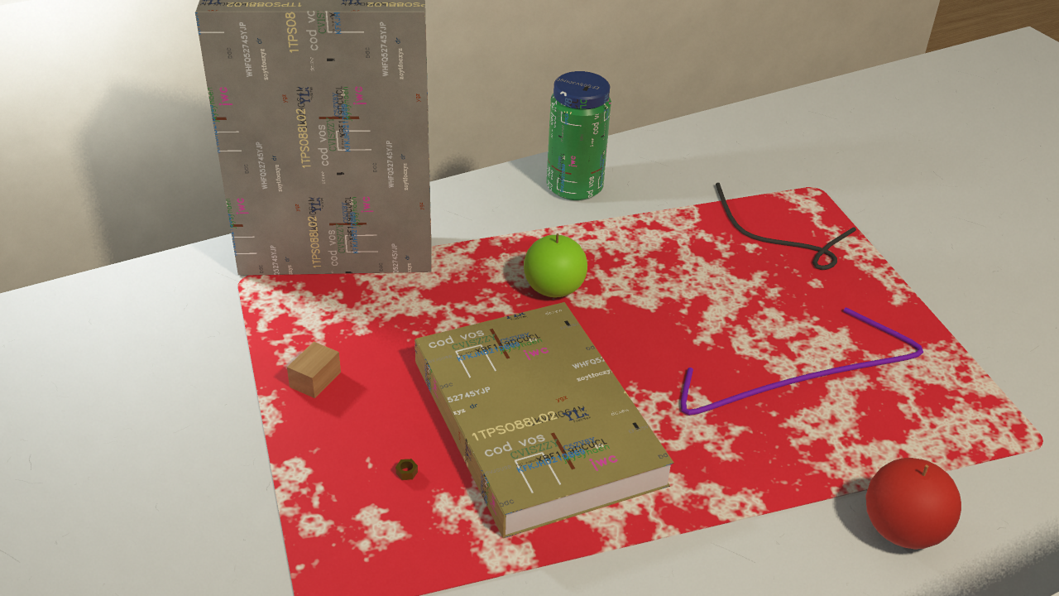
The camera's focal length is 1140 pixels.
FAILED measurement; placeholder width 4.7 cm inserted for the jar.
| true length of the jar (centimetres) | 14.1 |
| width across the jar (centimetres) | 6.4 |
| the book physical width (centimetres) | 15.7 |
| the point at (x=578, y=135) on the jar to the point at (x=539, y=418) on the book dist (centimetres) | 37.5 |
